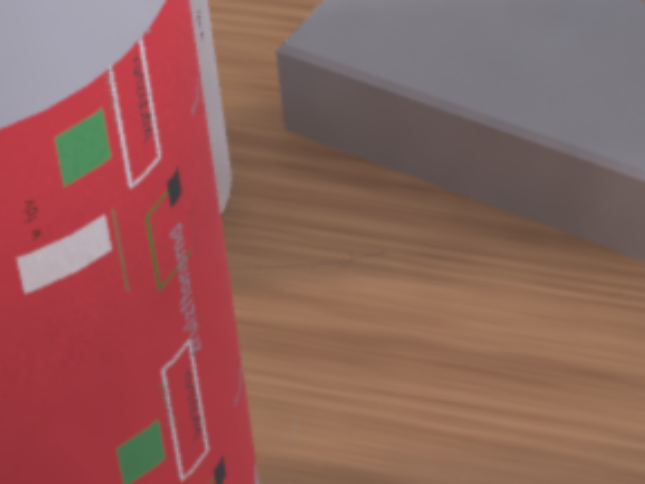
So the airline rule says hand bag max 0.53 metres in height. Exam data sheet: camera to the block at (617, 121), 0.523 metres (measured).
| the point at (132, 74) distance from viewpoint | 0.355 metres |
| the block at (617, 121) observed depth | 0.523 metres |
